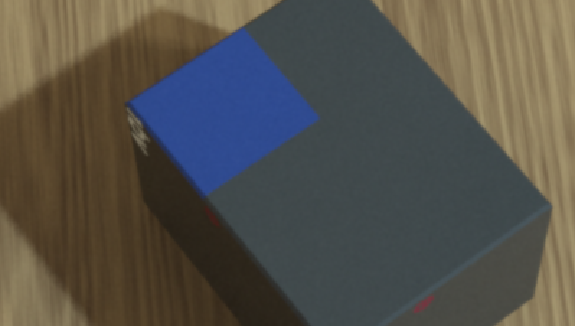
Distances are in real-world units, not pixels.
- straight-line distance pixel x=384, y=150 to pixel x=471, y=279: 3.1 centimetres
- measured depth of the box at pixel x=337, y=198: 42.9 centimetres
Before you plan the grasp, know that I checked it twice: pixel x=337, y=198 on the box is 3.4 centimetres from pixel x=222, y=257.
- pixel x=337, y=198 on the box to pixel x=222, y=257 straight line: 3.4 centimetres
